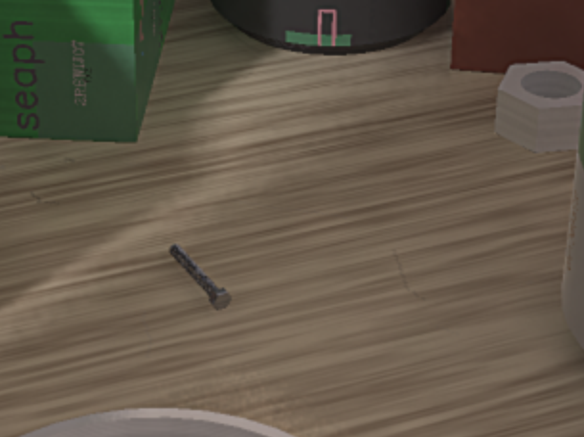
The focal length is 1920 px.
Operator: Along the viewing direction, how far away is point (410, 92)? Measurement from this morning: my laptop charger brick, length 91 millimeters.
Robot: around 543 millimeters
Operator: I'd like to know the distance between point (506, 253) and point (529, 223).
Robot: around 16 millimeters
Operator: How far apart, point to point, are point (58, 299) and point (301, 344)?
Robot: around 60 millimeters
